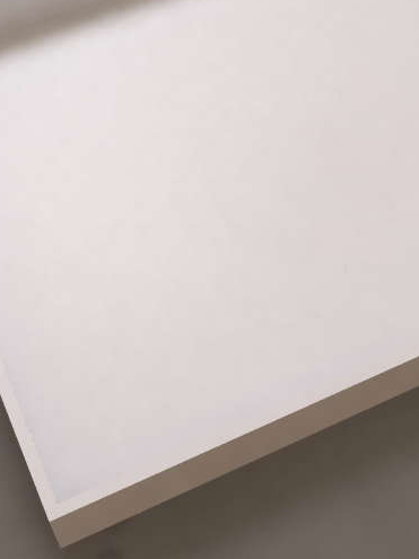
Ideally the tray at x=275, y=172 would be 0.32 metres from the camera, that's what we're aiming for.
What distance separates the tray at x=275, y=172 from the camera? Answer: 0.403 metres
